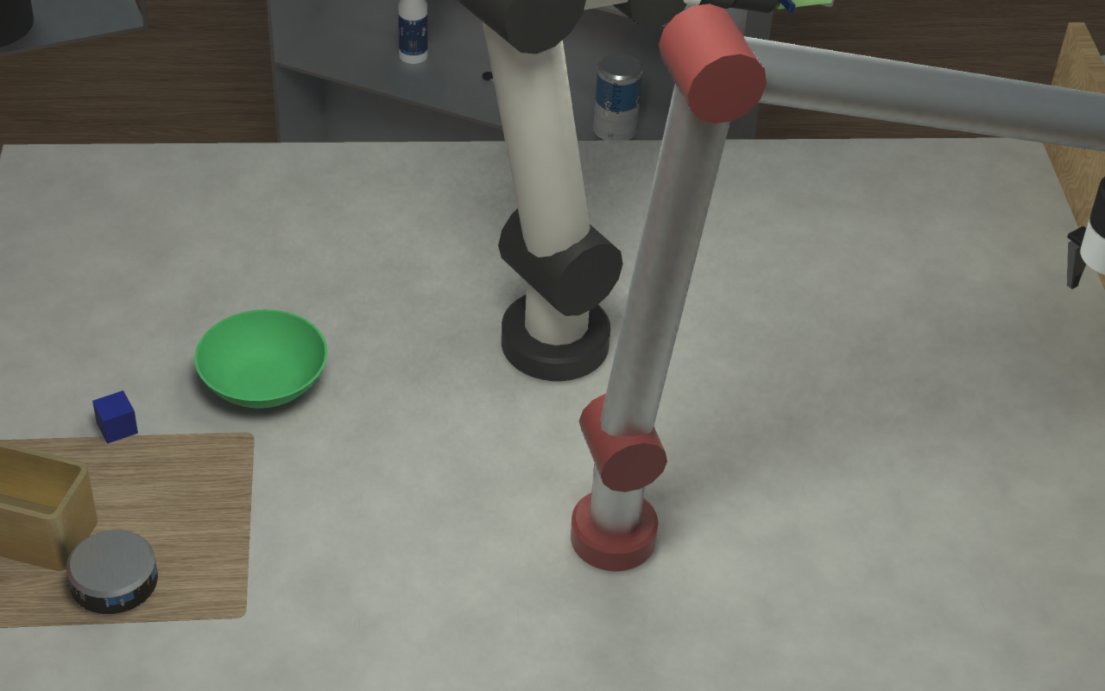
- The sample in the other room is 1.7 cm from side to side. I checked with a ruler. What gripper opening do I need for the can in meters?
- 0.08 metres.
